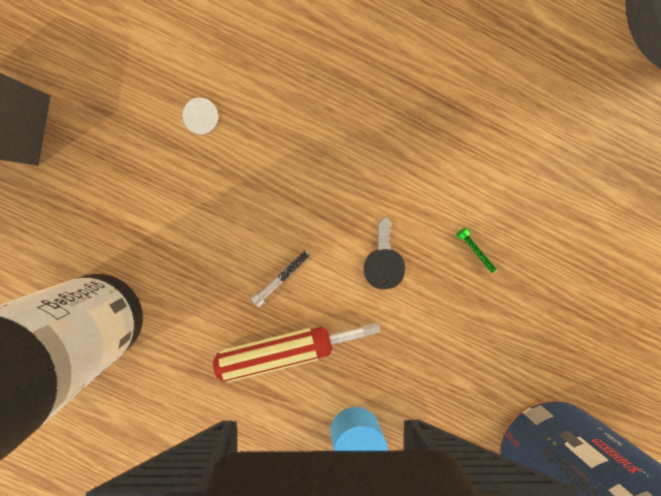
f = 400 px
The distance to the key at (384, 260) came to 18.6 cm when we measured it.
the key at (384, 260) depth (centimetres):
18.6
